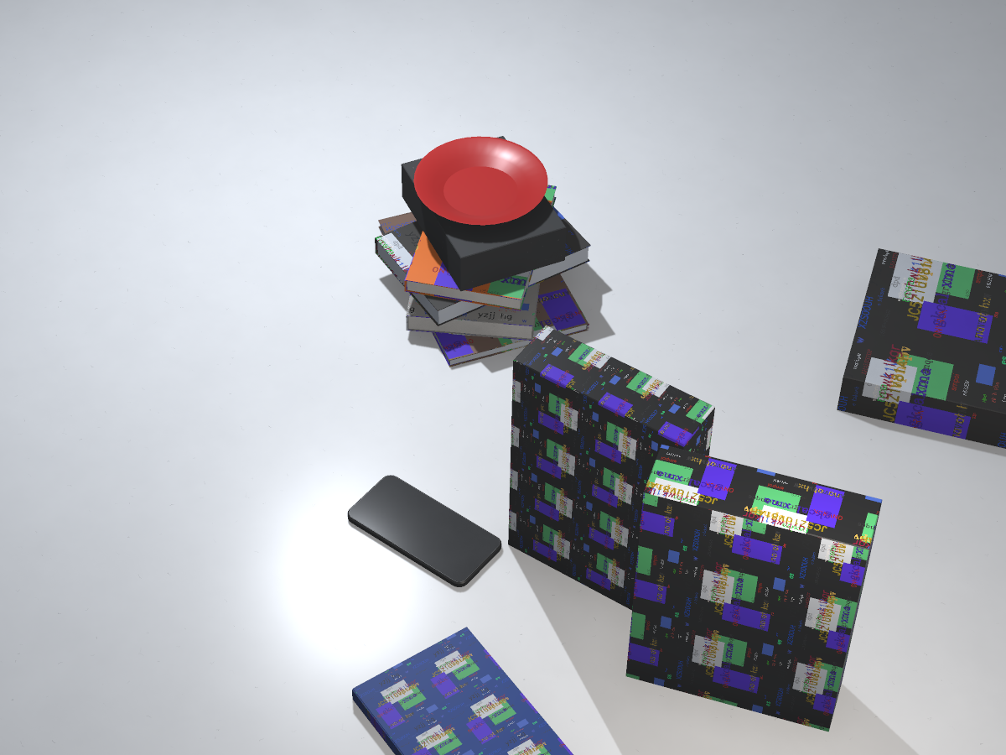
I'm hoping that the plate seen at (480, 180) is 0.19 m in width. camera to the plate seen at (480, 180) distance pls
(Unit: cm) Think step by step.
Physical size ≈ 14.2 cm
Opposite edges: (414, 180), (547, 180)
Size in the image = 547 − 414 = 133 px
Focal length ≈ 2140 px
Distance = focal length × physical size / size in the image = 2140 × 14.2 / 133 = 228.5 cm
